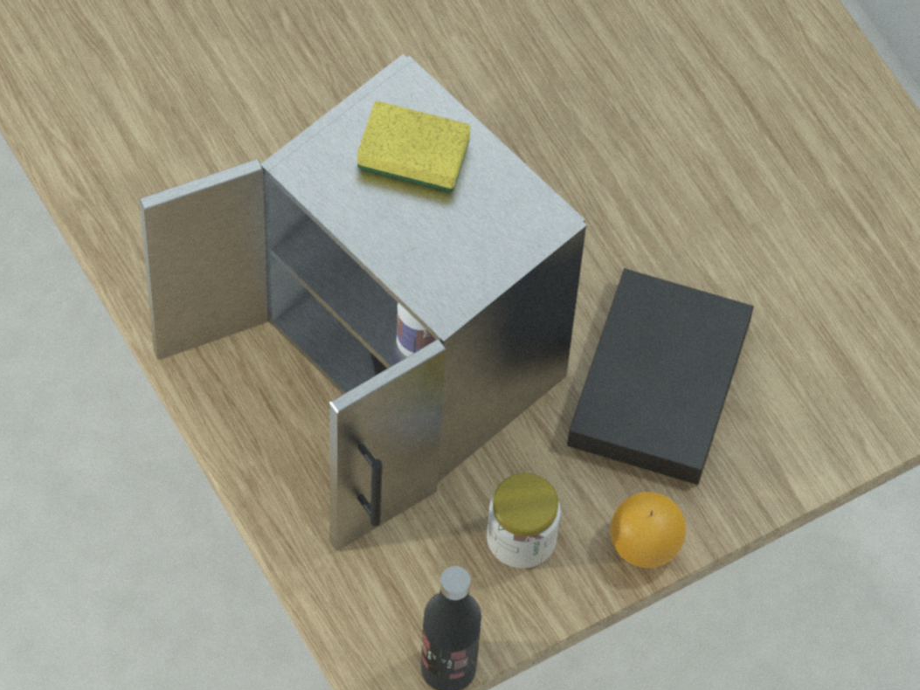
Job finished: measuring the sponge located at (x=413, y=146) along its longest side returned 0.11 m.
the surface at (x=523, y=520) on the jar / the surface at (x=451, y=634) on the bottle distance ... 0.19 m
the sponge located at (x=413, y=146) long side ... 0.11 m
